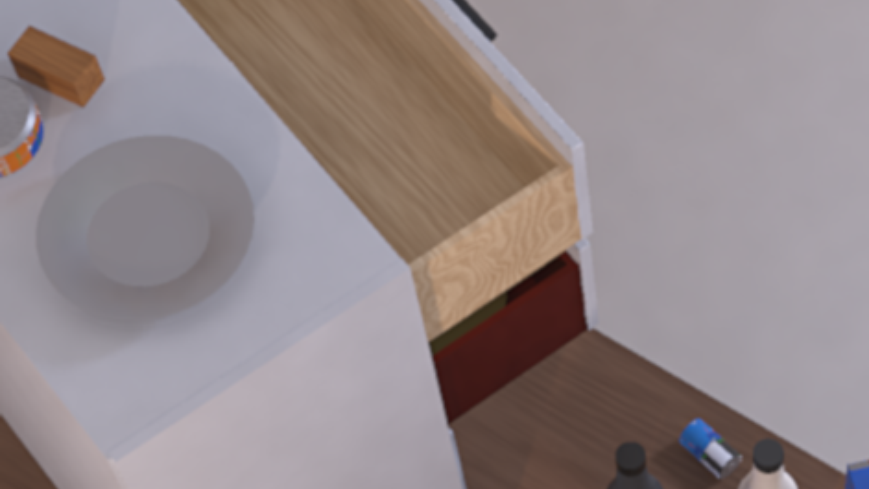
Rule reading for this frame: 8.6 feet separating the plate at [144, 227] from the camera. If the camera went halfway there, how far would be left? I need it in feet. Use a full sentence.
It works out to 4.3 feet.
